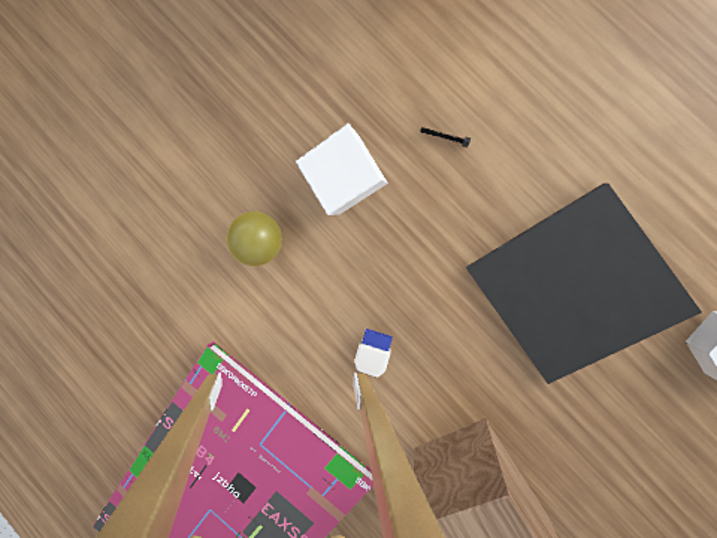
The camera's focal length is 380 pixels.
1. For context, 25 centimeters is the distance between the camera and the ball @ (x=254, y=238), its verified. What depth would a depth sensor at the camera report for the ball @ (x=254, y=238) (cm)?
That's given as 25 centimeters.
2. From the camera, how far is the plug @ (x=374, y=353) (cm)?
It's 28 centimeters away.
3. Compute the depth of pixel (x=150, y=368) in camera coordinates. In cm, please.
33 centimeters.
